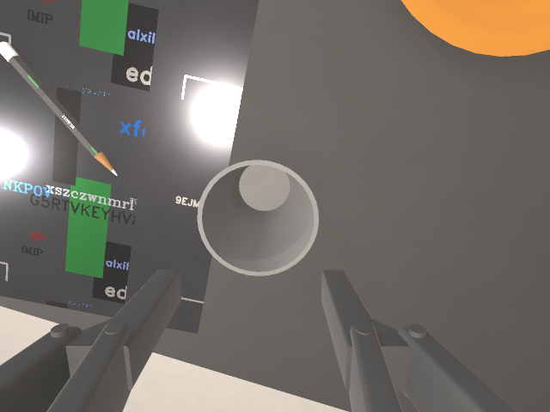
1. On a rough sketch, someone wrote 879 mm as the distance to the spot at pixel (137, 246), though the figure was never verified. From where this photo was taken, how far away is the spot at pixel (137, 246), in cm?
About 34 cm from the camera.
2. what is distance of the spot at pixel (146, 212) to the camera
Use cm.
I'd estimate 33.1 cm.
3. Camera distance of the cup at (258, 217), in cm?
It's about 30.9 cm away.
